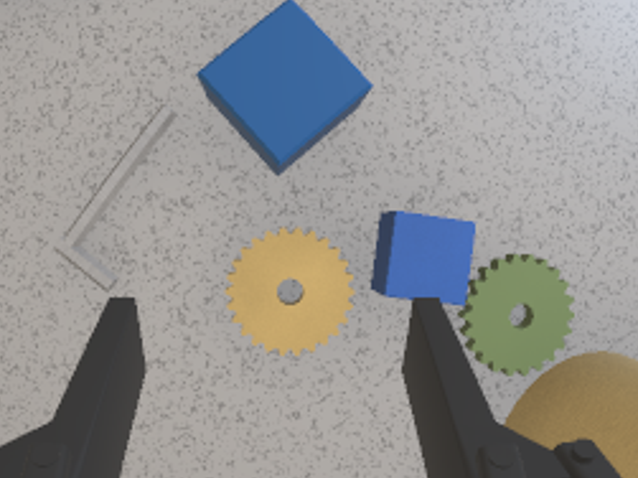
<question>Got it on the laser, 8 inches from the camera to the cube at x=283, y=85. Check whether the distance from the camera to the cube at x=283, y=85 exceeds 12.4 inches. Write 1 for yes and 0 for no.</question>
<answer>0</answer>
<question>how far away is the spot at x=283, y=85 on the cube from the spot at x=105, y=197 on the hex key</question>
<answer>3.5 inches</answer>
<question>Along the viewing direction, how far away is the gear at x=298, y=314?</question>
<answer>9.3 inches</answer>
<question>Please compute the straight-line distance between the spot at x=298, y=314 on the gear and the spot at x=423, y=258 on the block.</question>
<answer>2.1 inches</answer>
